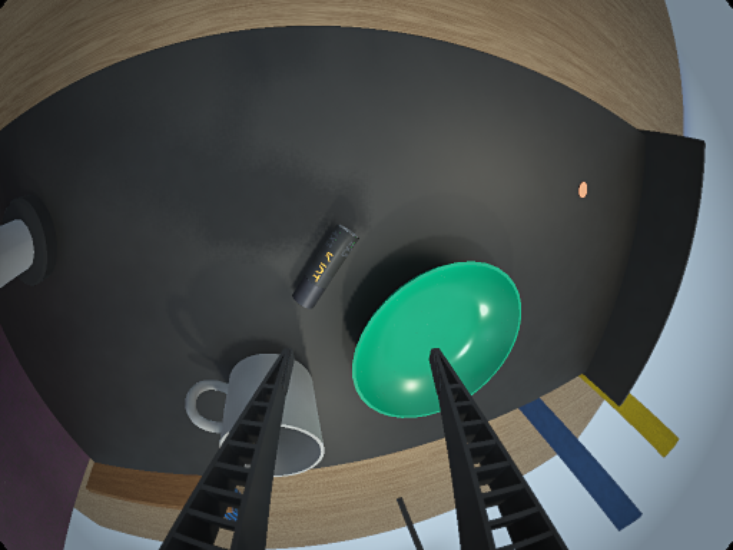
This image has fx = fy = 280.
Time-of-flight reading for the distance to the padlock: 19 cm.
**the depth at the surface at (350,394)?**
Around 30.2 cm.

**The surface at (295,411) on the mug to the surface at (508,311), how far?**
Just about 23.3 cm.

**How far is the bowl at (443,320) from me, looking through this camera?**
The bowl at (443,320) sits about 28.8 cm away.

